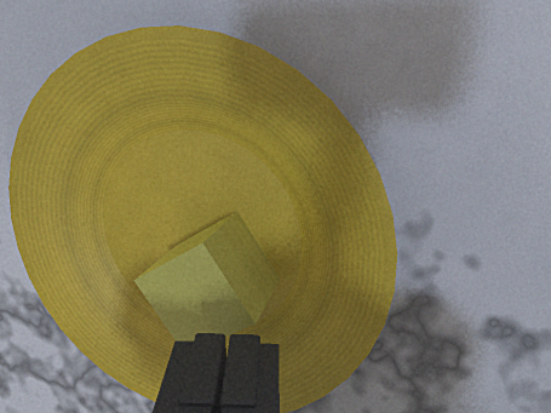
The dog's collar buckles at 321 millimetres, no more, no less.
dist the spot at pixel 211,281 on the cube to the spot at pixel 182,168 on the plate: 45 millimetres
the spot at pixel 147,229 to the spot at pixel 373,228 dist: 85 millimetres
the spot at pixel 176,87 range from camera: 130 millimetres
